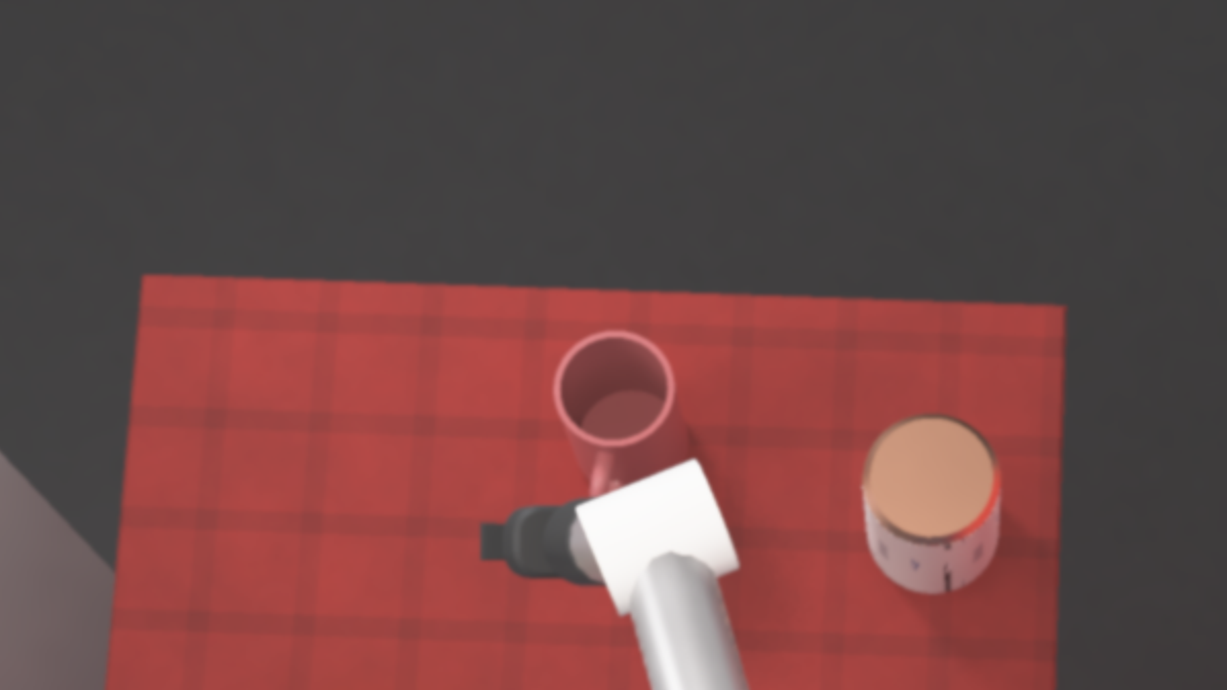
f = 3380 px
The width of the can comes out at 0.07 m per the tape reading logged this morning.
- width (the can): 0.07 m
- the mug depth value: 1.89 m
